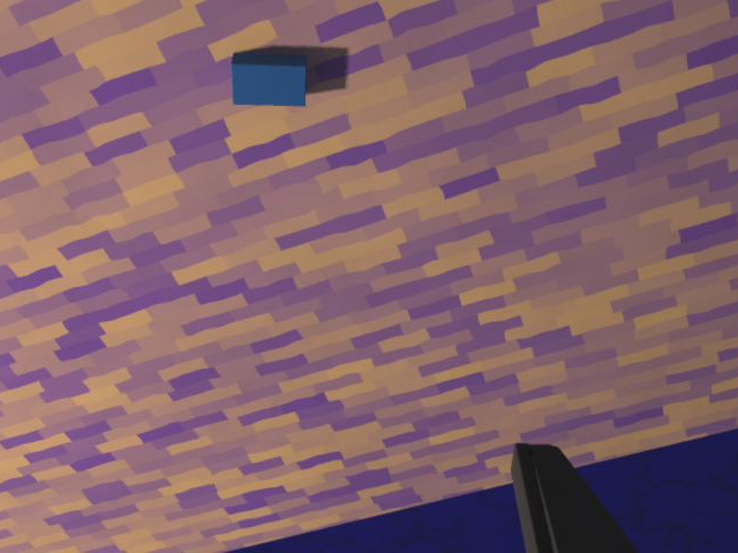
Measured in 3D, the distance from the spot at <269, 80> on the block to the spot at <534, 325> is 217 millimetres.
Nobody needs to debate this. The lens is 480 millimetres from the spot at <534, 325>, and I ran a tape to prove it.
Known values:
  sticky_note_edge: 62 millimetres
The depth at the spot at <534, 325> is 480 millimetres.
